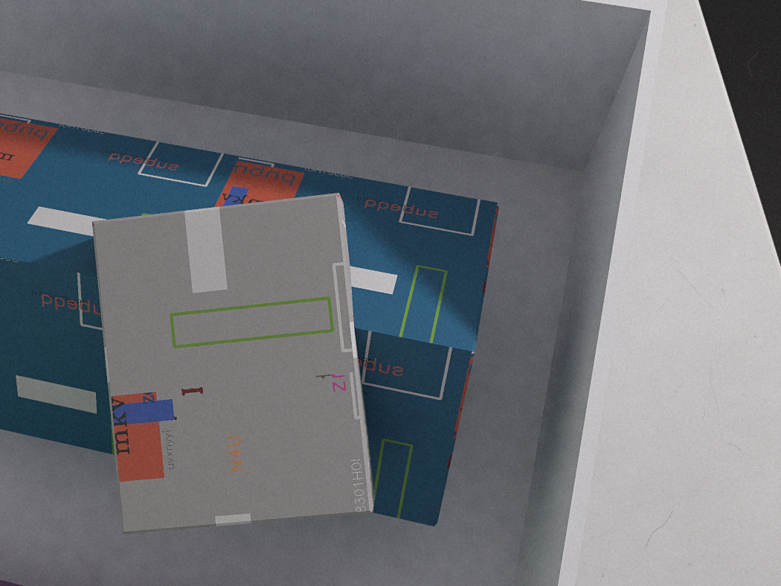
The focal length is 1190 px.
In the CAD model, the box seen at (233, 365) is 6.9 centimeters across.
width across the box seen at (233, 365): 6.9 centimeters
